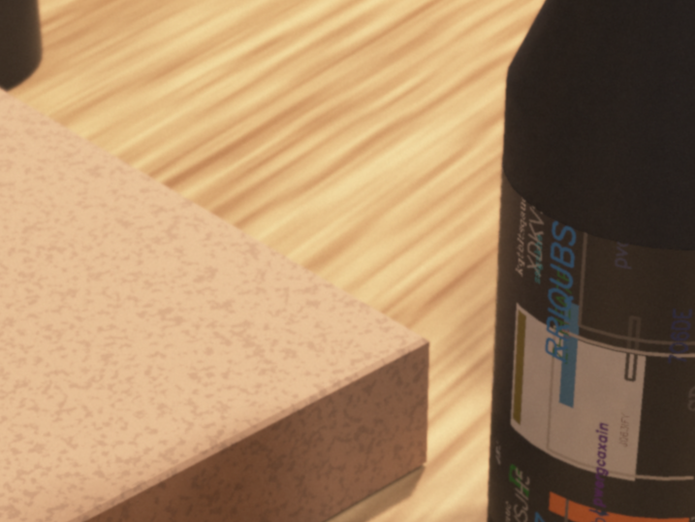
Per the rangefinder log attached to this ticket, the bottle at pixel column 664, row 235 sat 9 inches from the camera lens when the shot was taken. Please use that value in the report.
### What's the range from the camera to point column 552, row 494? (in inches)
10 inches.

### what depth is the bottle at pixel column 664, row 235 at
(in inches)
9 inches.

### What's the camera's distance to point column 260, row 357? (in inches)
11.3 inches.

